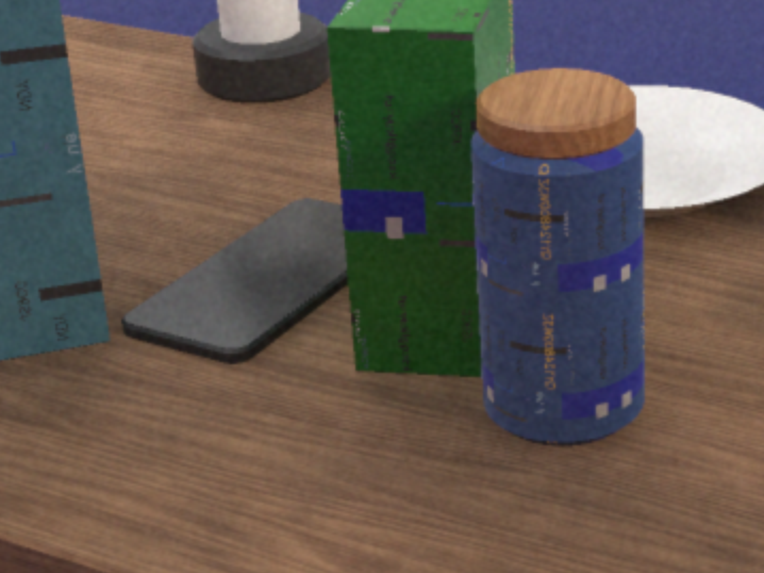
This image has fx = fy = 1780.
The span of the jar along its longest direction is 162 mm.
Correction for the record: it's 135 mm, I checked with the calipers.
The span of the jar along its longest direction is 135 mm.
